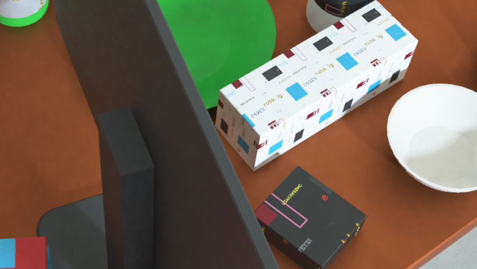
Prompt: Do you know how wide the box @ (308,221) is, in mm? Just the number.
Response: 89

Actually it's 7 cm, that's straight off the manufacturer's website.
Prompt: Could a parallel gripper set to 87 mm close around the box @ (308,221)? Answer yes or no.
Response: yes

